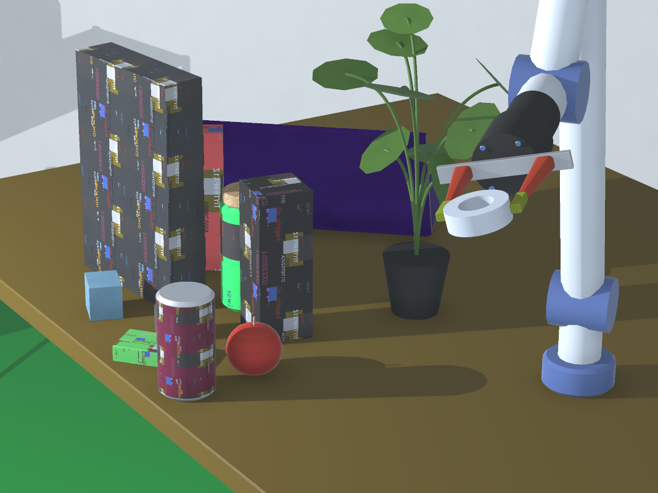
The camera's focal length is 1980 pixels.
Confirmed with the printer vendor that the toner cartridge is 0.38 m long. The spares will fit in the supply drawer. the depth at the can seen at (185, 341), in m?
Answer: around 2.19 m
